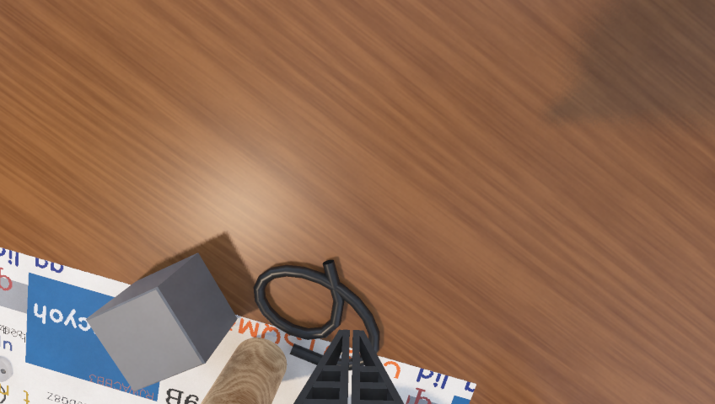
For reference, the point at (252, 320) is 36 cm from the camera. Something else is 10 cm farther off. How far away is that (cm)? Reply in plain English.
That would be 46 cm.
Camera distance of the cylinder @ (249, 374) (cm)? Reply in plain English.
32.2 cm from the camera.
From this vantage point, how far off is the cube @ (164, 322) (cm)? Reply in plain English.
Depth: 29.9 cm.
